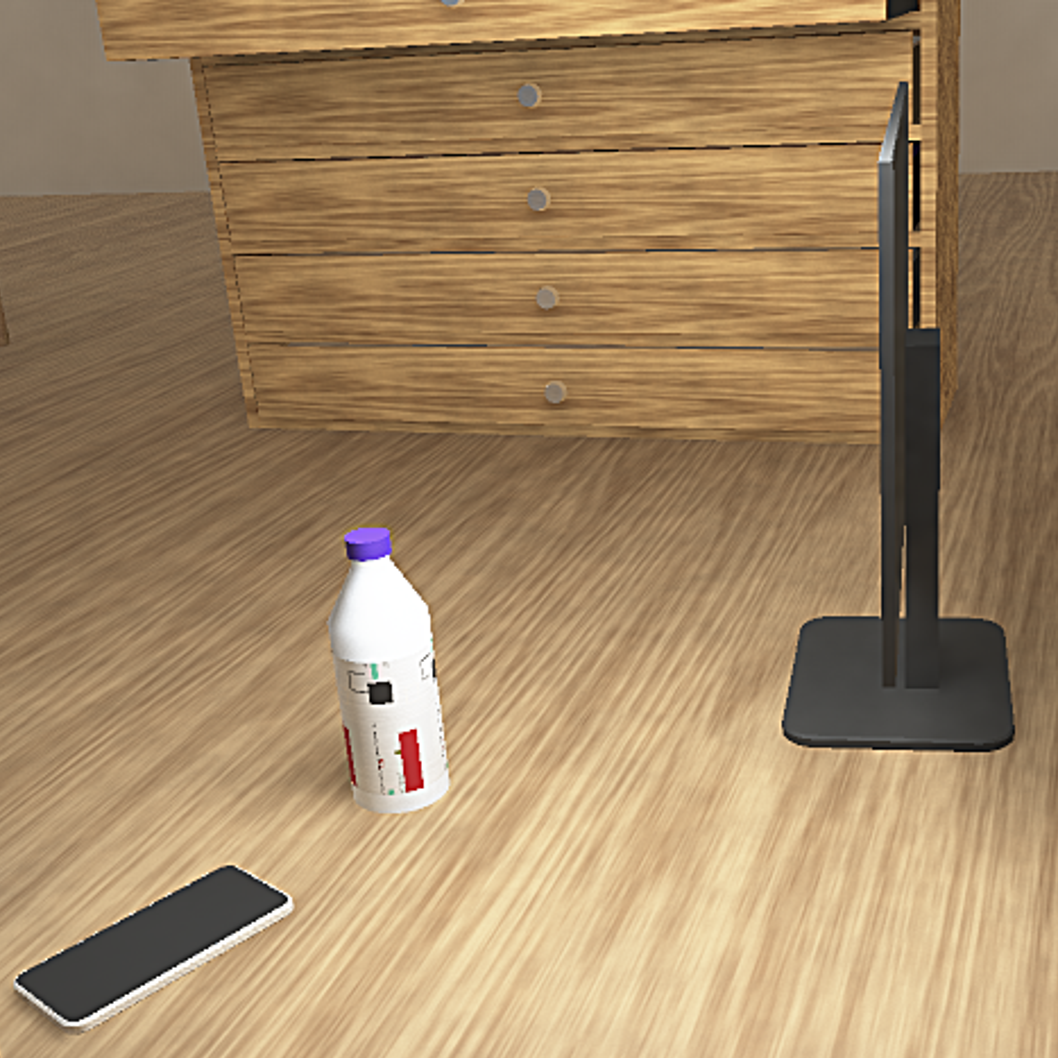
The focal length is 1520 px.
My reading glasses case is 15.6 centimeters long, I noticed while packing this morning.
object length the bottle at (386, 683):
20.2 centimeters
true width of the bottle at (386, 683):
6.7 centimeters
